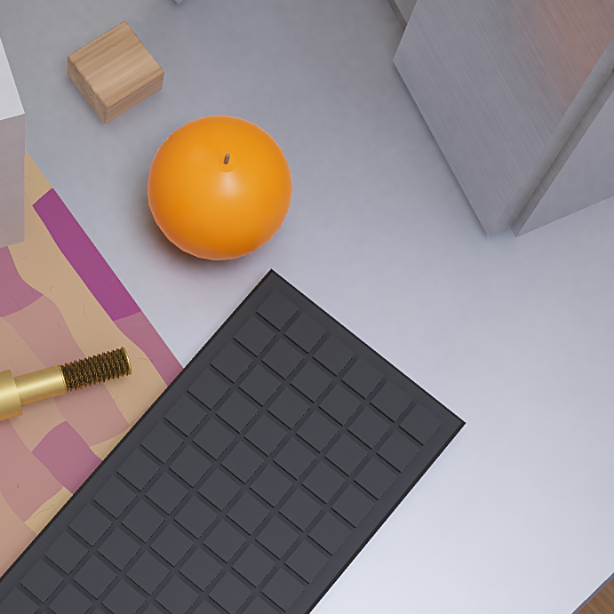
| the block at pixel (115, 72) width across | 0.04m |
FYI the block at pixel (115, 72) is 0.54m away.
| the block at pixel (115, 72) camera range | 0.54m |
